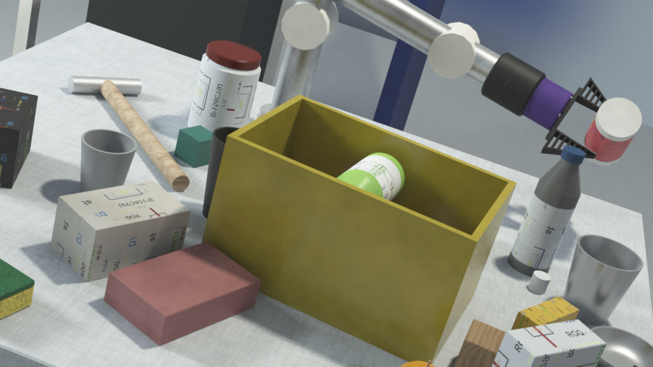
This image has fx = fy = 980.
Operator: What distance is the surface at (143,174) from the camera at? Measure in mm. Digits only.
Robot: 1330
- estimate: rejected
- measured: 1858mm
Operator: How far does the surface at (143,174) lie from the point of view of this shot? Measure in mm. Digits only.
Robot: 1858
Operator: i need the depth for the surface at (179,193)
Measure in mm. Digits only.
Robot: 1828
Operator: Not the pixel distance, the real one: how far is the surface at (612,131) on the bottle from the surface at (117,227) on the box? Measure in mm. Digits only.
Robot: 987
